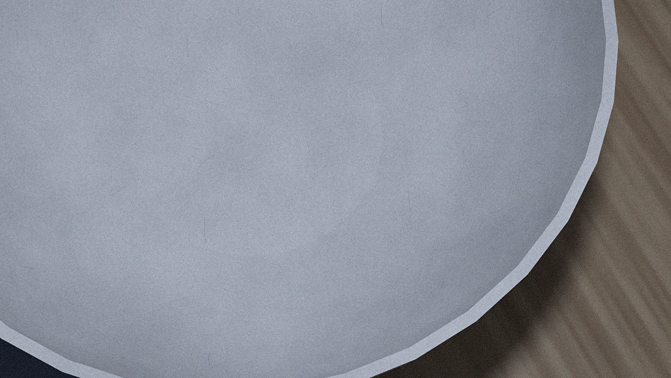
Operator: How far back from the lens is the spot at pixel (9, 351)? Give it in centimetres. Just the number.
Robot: 104.6
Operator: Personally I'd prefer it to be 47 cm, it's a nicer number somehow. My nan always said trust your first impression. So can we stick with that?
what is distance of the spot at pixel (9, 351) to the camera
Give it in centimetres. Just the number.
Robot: 104.6
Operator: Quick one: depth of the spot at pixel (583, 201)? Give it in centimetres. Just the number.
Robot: 38.7
